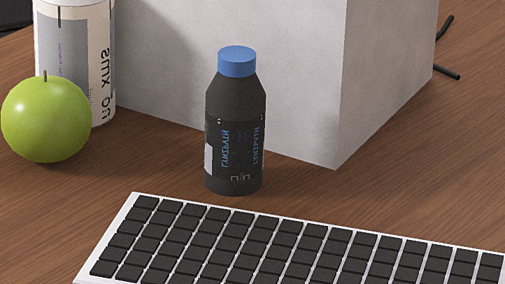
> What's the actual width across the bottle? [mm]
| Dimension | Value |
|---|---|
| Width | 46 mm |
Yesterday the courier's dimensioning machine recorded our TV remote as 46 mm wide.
46 mm.
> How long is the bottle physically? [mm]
120 mm.
